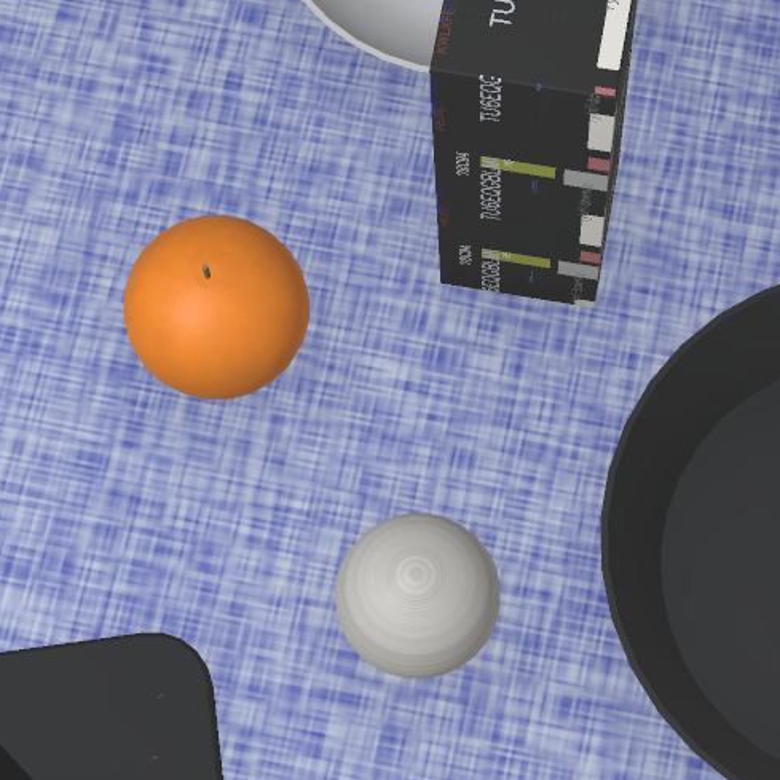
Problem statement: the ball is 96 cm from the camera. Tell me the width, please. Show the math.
Depth = 96.0 cm (as stated)
Edge pixels: (335, 595), (500, 595)
Apparent size = 500 - 335 = 165 px
Focal length: about 2540 px
True size = depth * apparent size / focal length = 96.0 * 165 / 2540 = 6.2 cm
